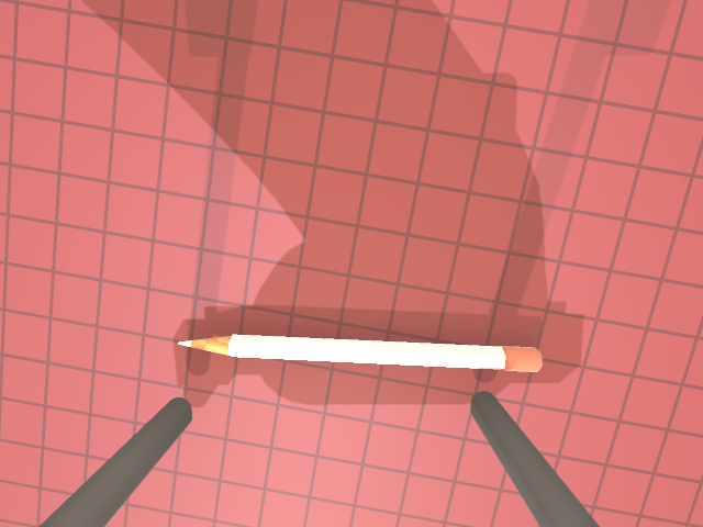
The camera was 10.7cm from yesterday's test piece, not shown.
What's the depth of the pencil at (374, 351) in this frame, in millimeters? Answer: 114
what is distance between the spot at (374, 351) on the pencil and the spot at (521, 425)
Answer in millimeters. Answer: 63
